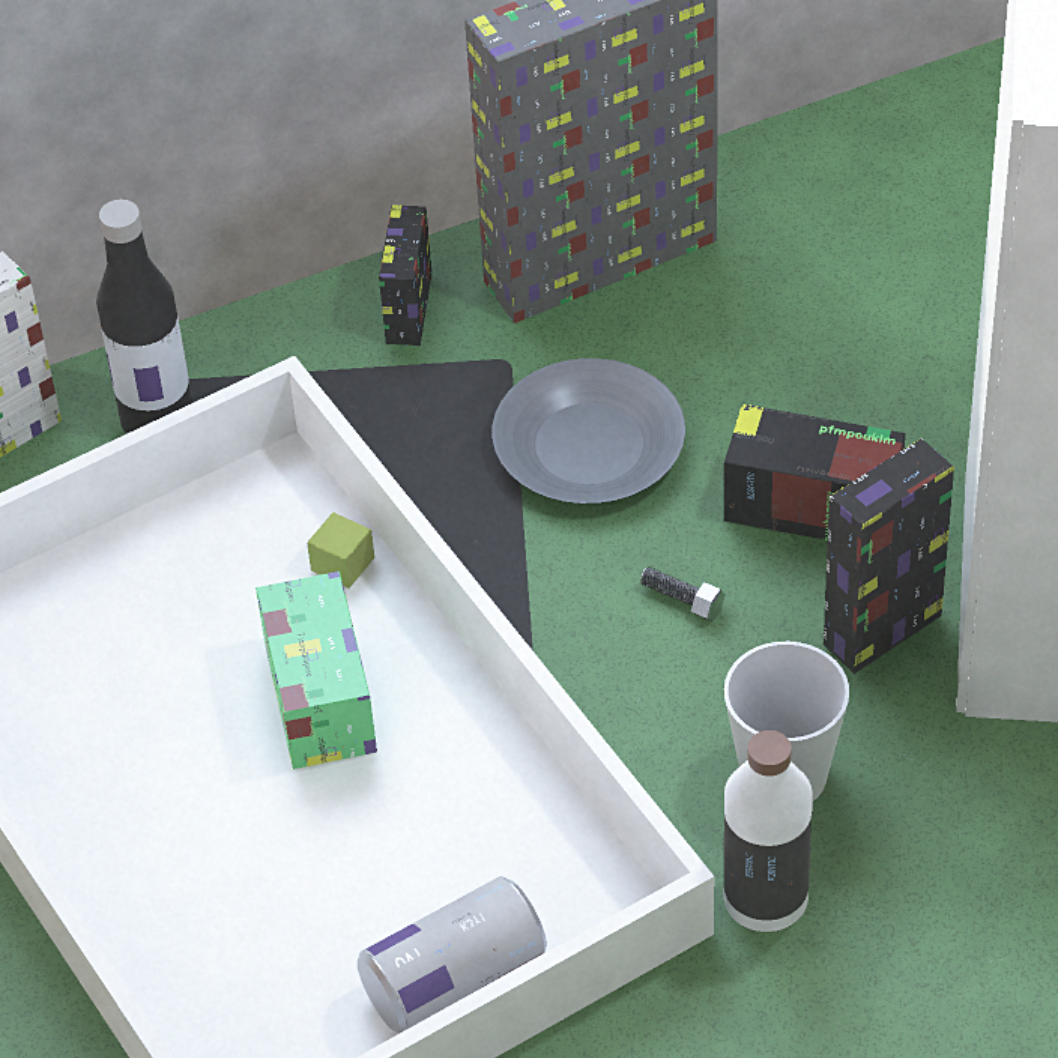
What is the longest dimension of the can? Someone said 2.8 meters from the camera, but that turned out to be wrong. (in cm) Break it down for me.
Distance ≈ 243.6 cm
Edges: (370, 997), (532, 908)
Size in the image = √((532 - 370)² + (997 - 908)²) = 185 px
Focal length ≈ 3470 px
Physical size = distance · size in the image / focal length = 243.6 · 185 / 3470 = 13.0 cm
